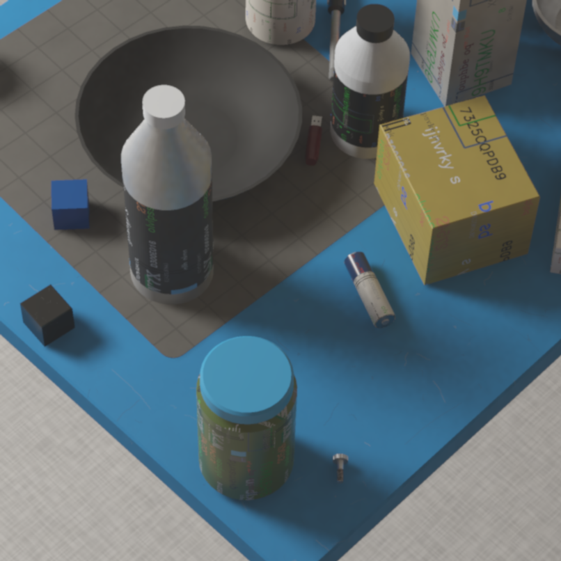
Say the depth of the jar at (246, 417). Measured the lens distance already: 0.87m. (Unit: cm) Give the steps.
Depth = 87.0 cm (given)
No estimate is needed, so the answer is 87.0 cm.
